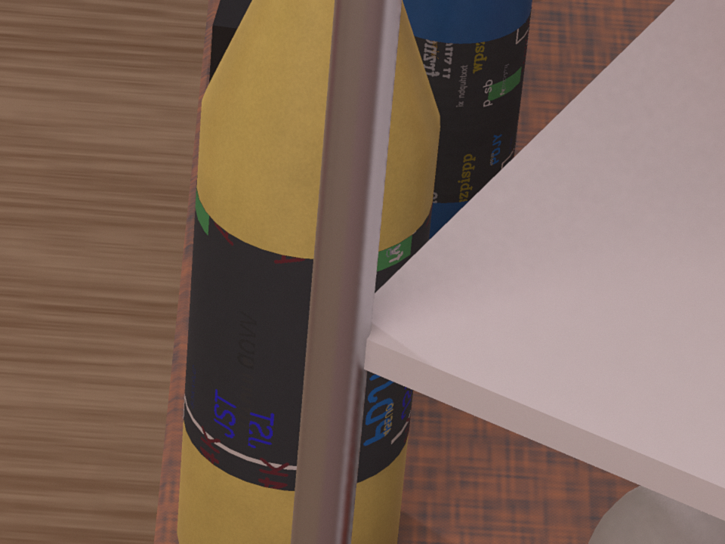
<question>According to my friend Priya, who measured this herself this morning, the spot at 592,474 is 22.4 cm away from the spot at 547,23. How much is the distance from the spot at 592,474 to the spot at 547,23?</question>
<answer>22.4 cm</answer>
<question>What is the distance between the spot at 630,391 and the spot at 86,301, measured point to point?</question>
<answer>approx. 138.6 cm</answer>
